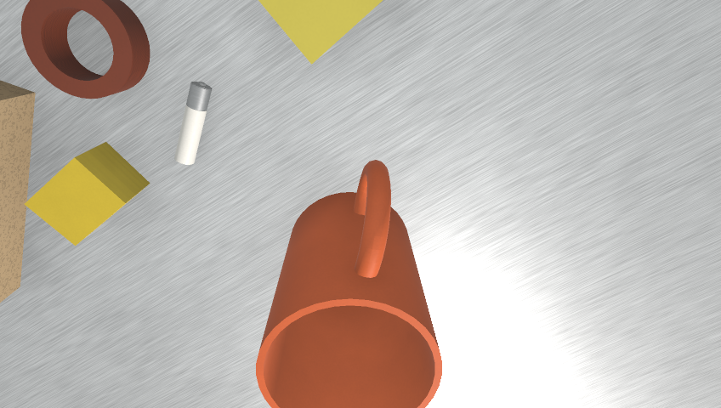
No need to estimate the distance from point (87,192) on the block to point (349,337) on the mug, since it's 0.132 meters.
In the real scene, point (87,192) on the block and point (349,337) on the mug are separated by 0.132 meters, point to point.
